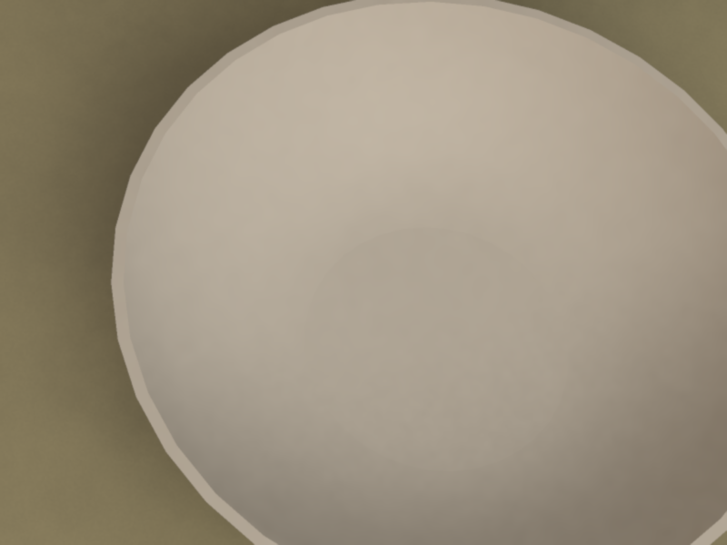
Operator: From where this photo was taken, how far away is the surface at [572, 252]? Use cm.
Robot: 47.5 cm.
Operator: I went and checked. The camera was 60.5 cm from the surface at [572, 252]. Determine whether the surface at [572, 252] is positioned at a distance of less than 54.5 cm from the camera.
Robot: No.
